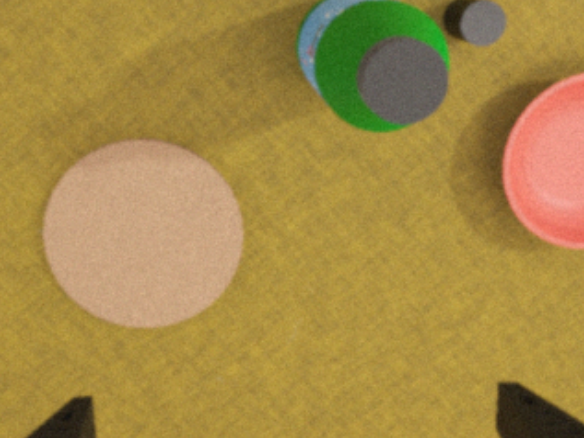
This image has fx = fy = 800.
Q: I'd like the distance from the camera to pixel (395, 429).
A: 466 millimetres
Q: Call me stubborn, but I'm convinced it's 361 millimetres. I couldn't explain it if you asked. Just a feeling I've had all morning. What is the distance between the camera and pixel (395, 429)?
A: 466 millimetres
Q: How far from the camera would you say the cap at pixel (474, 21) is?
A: 366 millimetres
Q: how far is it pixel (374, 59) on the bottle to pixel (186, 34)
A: 140 millimetres
